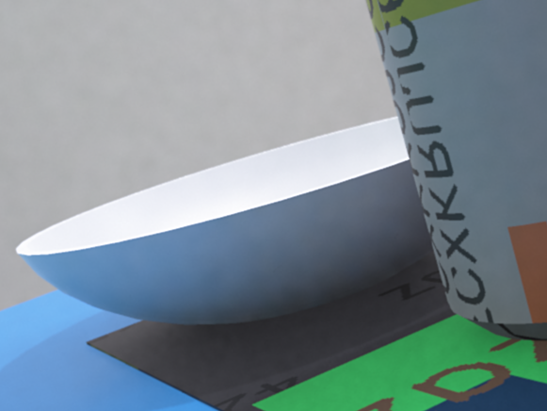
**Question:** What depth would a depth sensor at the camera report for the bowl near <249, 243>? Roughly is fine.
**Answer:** 0.24 meters

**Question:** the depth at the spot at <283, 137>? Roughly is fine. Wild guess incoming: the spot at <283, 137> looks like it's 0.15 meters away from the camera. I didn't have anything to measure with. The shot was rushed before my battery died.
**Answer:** 3.1 meters

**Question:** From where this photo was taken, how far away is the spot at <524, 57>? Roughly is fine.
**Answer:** 0.18 meters

